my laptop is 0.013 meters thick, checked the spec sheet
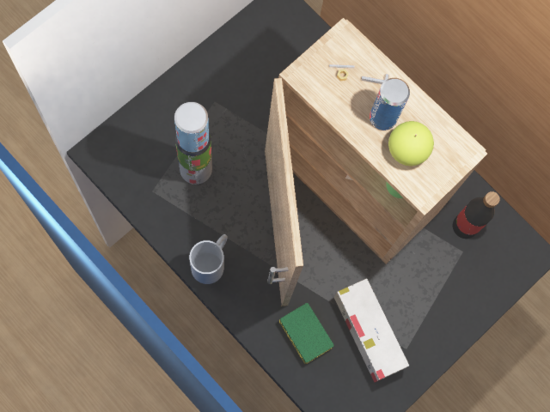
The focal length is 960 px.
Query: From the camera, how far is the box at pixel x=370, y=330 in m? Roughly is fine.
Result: 2.1
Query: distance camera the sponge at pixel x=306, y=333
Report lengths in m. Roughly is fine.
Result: 2.1
